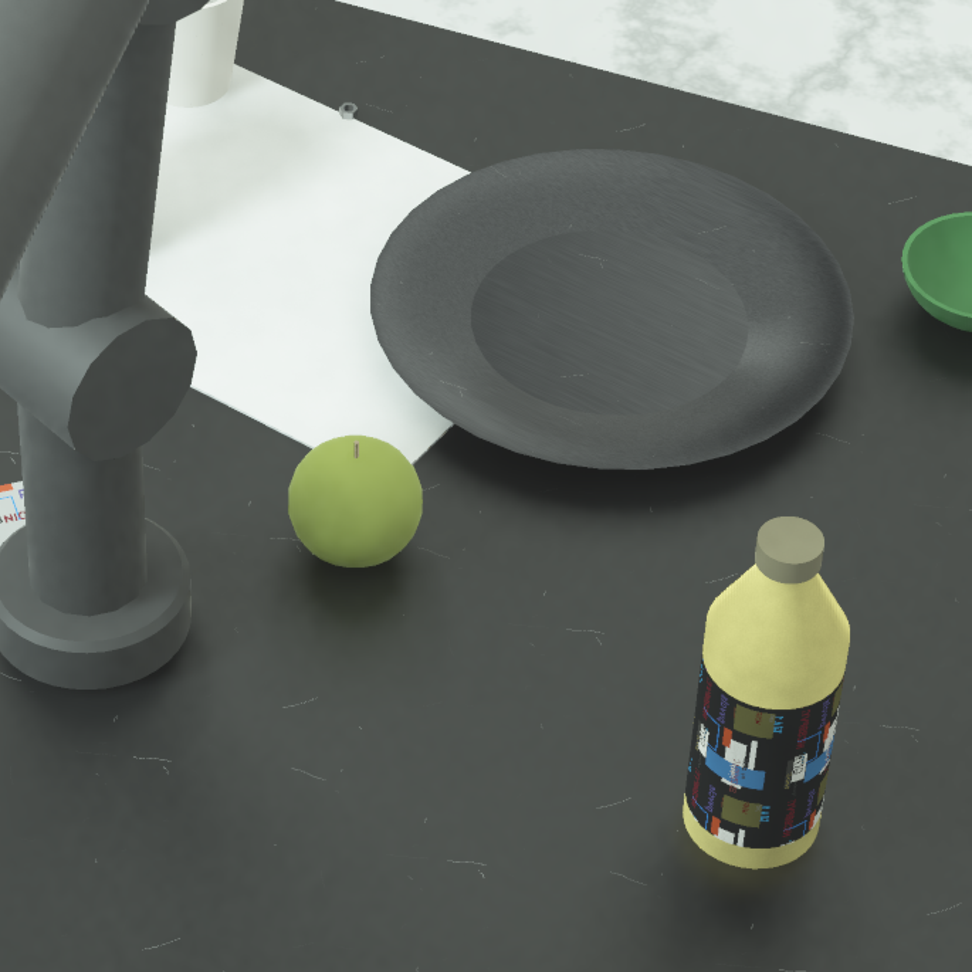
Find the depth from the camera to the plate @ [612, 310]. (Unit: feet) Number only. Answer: 6.5
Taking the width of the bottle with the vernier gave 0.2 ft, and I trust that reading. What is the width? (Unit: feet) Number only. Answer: 0.2
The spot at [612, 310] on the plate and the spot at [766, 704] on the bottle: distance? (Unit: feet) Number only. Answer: 1.3
